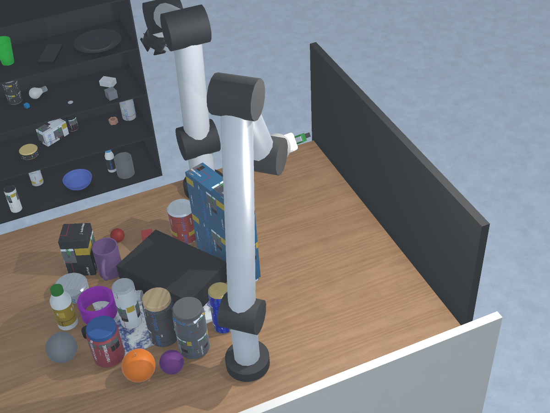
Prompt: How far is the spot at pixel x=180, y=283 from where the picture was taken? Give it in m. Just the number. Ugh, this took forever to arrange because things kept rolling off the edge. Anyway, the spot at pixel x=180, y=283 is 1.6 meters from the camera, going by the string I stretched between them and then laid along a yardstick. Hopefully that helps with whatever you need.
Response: 1.6

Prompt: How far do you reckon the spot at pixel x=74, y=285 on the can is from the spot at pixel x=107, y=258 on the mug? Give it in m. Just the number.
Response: 0.09

